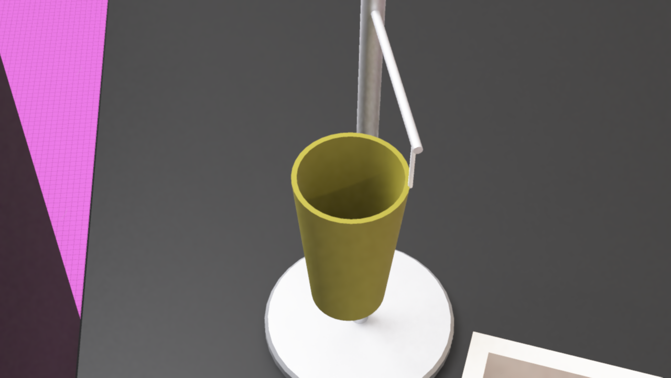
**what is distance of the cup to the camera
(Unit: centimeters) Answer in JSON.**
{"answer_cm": 60.8}

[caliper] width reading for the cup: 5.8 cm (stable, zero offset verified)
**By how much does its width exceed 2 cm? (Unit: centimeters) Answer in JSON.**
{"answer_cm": 3.8}

